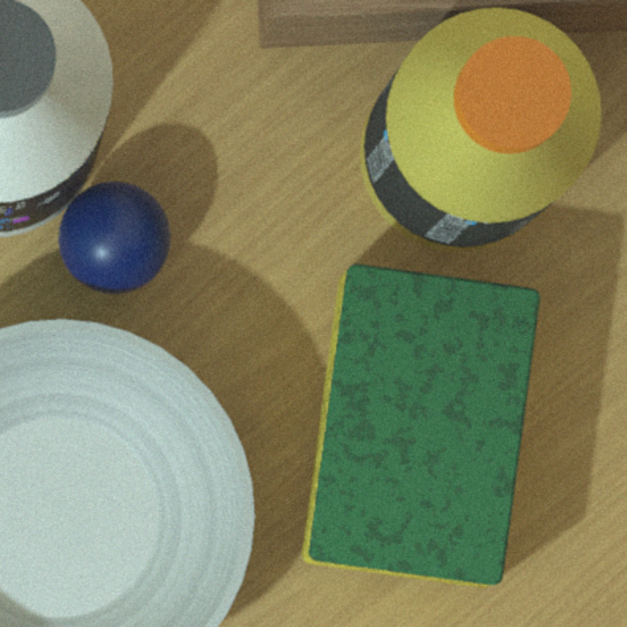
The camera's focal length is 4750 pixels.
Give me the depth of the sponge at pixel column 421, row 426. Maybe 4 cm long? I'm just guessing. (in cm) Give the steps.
True size ≈ 8.7 cm
Edges: (401, 575), (441, 275)
Size in the image = √((441 - 401)² + (575 - 275)²) = 303 px
Distance from the camera = focal length · true size / size in the image = 4750 · 8.7 / 303 = 136.4 cm
